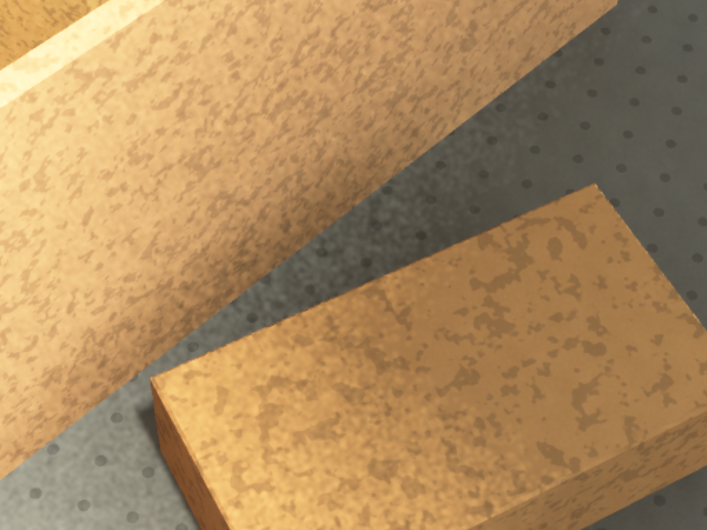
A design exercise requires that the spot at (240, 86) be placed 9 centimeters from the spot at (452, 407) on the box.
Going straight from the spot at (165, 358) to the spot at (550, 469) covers 11 centimeters.
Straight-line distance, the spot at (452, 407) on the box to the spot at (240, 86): 8 centimeters.
